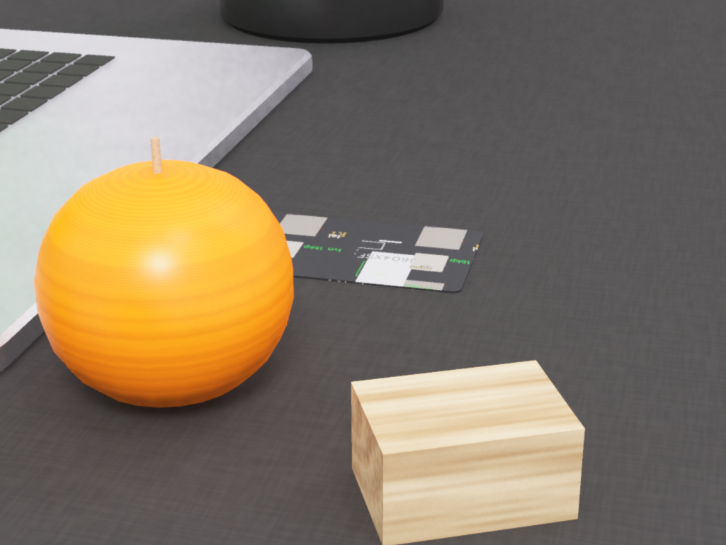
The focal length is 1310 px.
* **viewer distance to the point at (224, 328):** 35.6 cm.
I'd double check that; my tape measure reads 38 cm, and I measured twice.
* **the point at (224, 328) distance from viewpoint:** 38 cm.
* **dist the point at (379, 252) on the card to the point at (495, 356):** 9.1 cm.
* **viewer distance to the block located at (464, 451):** 34.2 cm.
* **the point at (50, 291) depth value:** 38.5 cm.
